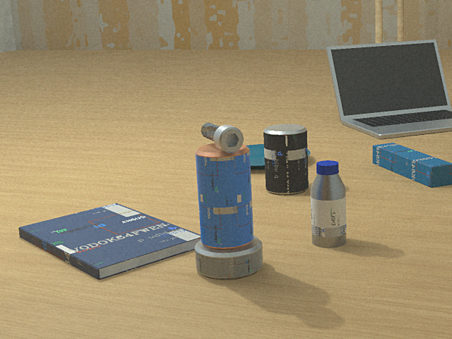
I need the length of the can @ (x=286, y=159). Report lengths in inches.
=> 4.7 inches
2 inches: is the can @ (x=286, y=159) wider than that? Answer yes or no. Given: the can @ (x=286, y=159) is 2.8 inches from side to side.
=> yes
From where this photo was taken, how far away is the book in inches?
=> 39.6 inches
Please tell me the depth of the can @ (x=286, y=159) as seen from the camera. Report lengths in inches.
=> 47.9 inches
